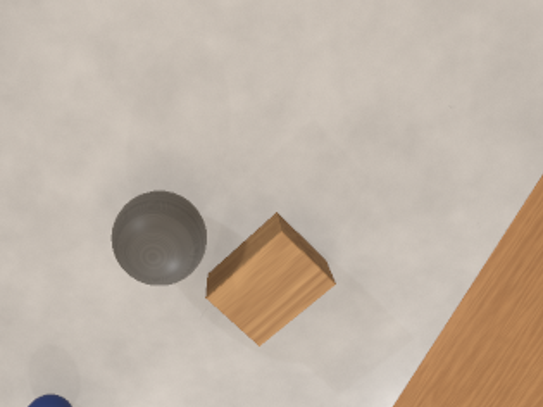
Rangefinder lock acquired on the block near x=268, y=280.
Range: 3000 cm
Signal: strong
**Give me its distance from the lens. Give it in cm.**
I think there's been a mix-up: it looks like 37.1 cm, not 3000 cm.

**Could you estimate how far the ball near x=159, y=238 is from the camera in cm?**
Approximately 33.1 cm.

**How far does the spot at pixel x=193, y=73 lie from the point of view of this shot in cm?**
It's roughly 36.4 cm from the lens.

